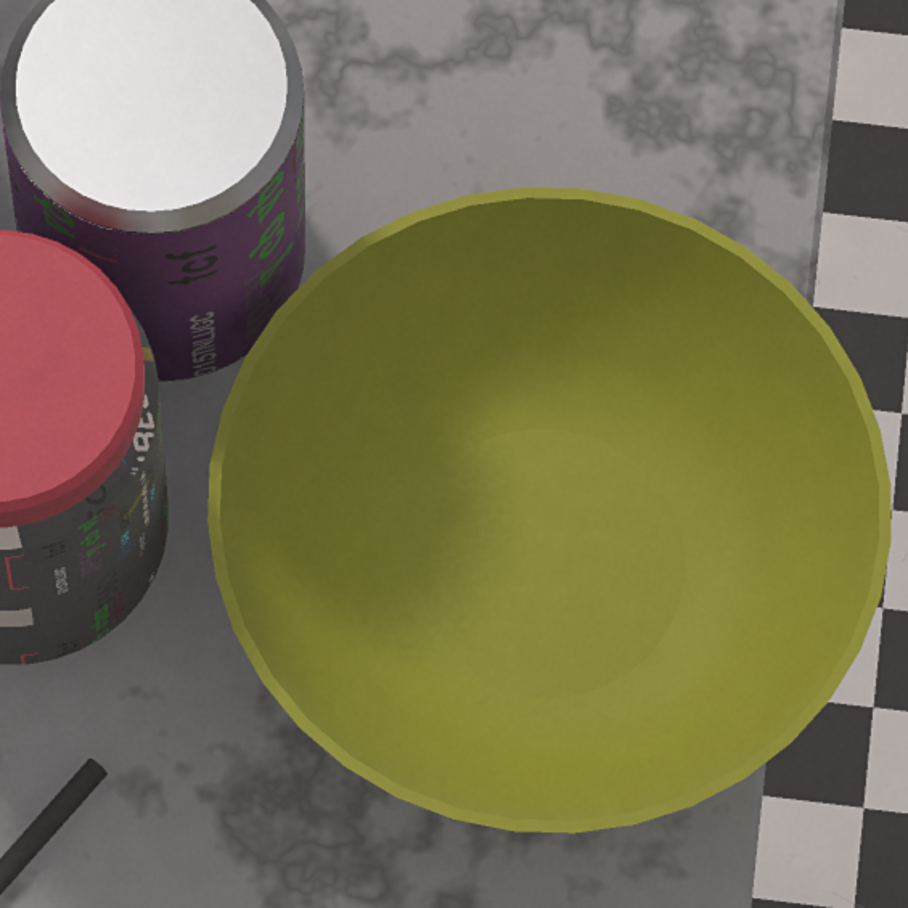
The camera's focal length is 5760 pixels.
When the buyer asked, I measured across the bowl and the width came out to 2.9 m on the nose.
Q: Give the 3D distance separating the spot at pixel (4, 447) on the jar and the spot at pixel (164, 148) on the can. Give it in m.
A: They're about 0.09 m apart.
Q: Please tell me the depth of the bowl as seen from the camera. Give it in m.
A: I'd say 1.47 m.
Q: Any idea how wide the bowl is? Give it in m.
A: 2.9 m can't be right. It looks like about 0.17 m.
